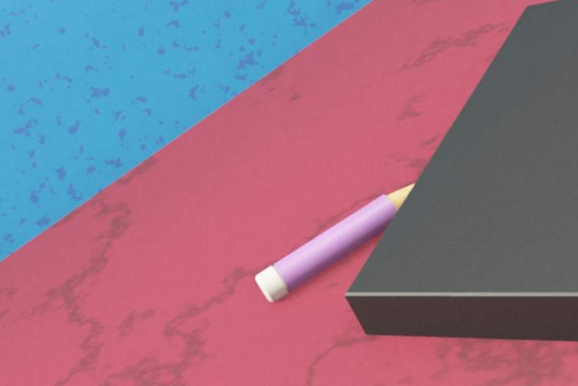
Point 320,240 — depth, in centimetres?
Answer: Approximately 39.3 cm.
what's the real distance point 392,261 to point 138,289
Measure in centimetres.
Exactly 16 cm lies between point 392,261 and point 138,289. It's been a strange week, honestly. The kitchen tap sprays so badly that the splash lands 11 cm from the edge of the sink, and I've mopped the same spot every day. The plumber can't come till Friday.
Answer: Based on your figure, 16 cm.
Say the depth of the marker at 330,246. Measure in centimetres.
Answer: The camera is 41.4 cm from the marker at 330,246.
